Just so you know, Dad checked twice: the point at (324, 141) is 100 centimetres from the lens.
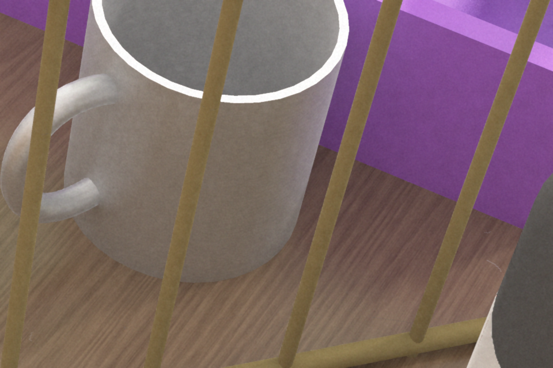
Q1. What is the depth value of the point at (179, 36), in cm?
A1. approx. 96.3 centimetres

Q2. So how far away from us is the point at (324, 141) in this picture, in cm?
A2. 100 centimetres

